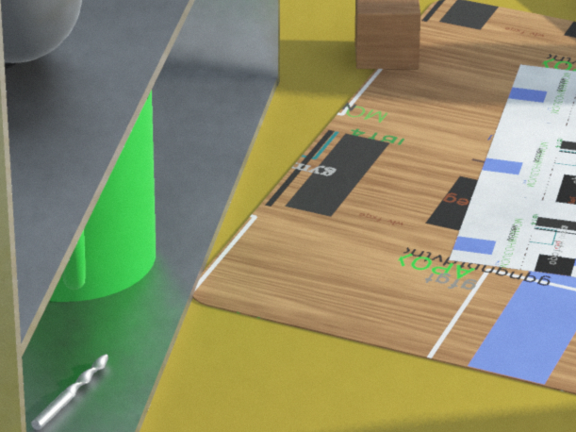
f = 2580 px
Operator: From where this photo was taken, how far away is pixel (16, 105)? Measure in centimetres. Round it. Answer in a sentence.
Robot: Pixel (16, 105) sits about 107 cm away.
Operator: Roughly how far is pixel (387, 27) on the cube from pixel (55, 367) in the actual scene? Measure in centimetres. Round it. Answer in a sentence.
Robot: I get 34 cm.
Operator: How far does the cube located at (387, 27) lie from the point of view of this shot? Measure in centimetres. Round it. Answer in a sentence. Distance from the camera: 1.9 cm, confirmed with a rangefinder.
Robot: About 141 cm, going by the photo. Is 1.9 cm a typo?
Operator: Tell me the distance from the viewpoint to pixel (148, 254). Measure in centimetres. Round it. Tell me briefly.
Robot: Depth: 124 cm.
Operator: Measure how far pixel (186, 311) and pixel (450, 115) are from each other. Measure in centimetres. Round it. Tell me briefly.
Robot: About 23 cm apart.
